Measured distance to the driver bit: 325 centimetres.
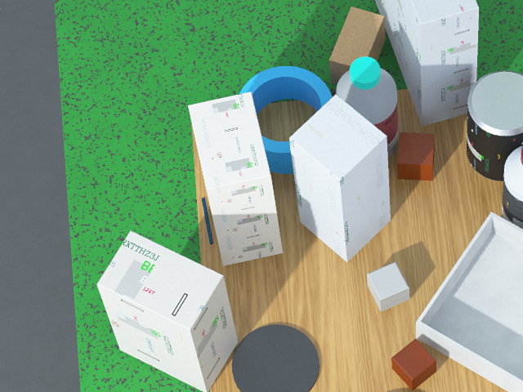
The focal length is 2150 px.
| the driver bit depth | 325 centimetres |
